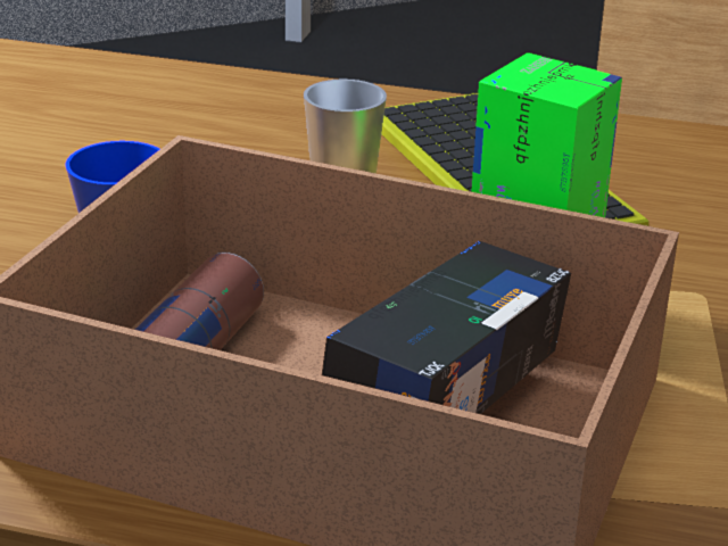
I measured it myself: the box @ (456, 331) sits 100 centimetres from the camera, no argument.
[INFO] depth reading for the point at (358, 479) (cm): 94
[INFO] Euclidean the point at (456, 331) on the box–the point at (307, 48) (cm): 333
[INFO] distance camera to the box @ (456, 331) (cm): 100
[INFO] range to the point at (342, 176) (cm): 120
